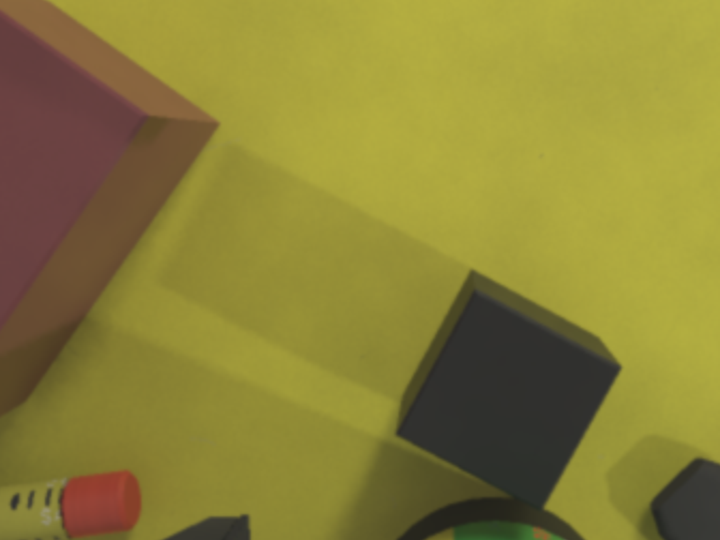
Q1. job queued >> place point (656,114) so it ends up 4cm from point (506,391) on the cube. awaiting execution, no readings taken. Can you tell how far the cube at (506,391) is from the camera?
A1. 19cm.

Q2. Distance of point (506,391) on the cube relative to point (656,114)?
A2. 7.2cm.

